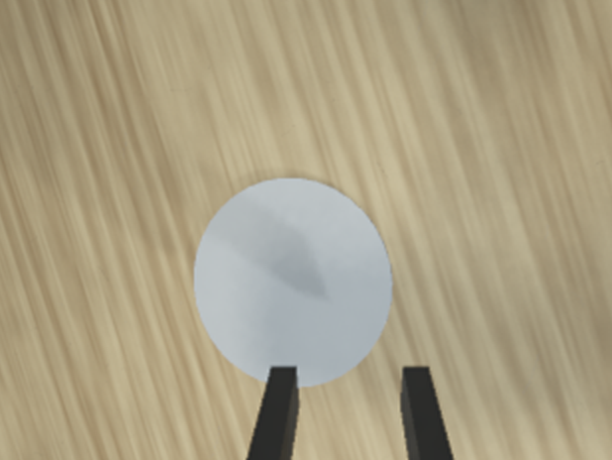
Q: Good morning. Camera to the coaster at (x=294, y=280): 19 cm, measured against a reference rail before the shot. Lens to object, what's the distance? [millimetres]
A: 190 mm
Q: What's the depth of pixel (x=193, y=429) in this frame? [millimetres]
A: 209 mm
